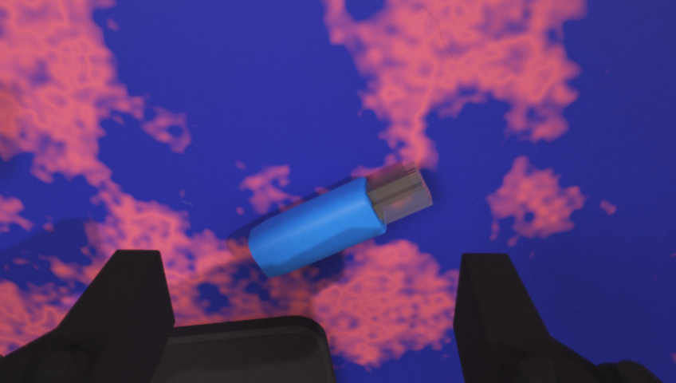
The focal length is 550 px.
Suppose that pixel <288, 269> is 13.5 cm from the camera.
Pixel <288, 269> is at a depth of 13.5 cm.
